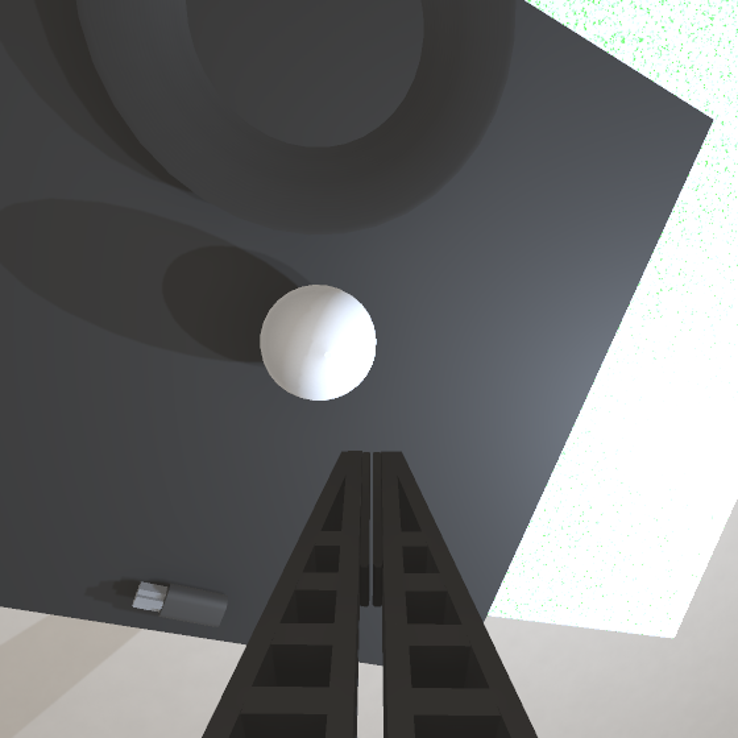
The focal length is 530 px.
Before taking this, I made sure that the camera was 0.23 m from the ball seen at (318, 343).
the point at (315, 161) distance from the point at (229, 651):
1.358 m
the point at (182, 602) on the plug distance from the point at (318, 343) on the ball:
0.175 m
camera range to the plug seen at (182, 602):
0.293 m
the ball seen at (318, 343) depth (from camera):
0.23 m
